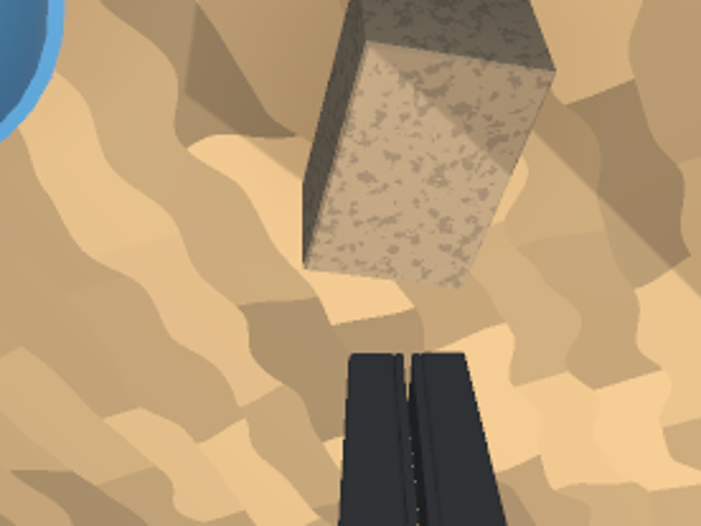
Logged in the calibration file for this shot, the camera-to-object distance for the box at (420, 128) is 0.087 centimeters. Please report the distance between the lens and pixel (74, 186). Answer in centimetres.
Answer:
Estimated at 25.1 centimeters.
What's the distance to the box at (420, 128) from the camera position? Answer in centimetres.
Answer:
About 19.9 centimeters, going by the photo. Is 0.087 centimeters a typo?
